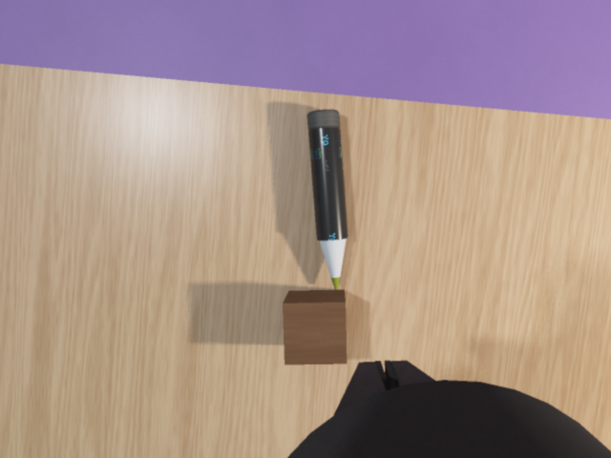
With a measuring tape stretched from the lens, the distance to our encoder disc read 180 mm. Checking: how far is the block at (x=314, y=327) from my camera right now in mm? 251 mm
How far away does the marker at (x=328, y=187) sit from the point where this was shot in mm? 260 mm
